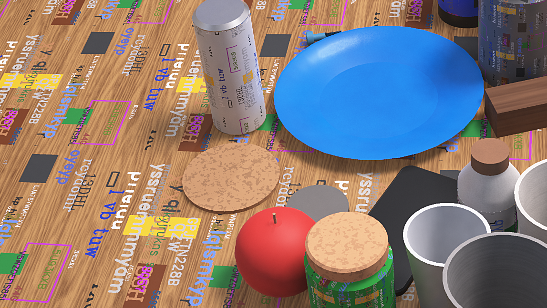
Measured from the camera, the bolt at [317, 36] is 46.4 inches away.
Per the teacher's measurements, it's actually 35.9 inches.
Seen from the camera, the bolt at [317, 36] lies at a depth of 35.9 inches.
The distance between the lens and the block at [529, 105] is 31.4 inches.
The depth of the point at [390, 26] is 35.5 inches.
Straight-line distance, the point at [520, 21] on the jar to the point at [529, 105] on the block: 2.4 inches.
